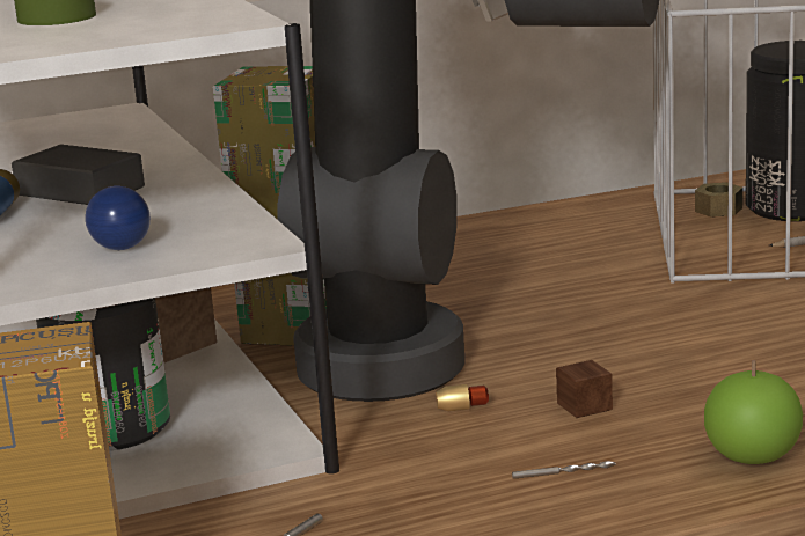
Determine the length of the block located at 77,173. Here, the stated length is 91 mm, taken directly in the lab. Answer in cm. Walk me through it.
Physical span = 9.1 cm (as stated)
No estimate is needed, so the answer is 9.1 cm.
